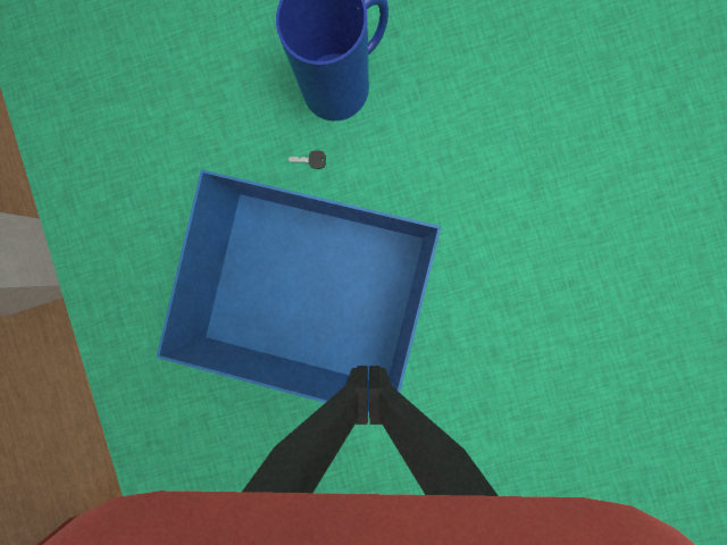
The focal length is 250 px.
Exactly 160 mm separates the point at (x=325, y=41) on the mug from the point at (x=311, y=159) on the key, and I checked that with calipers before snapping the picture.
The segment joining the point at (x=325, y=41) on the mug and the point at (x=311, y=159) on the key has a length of 160 mm.
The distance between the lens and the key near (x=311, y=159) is 381 mm.
